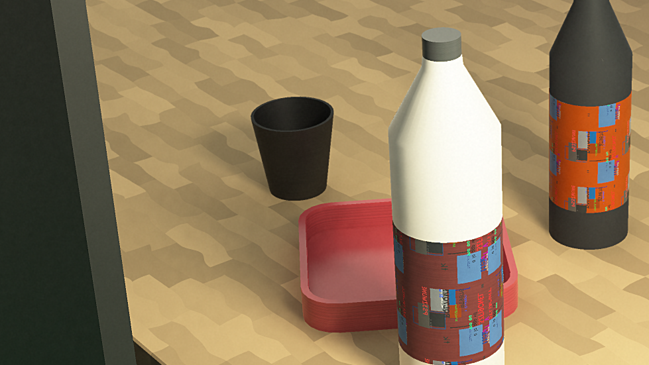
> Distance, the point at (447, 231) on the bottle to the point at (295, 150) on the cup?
0.41 metres
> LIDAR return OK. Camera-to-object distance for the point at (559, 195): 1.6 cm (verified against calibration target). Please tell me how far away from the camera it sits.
That 1.6 cm doesn't fit this picture. I'd estimate 1.55 metres.
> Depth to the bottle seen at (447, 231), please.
1.27 metres
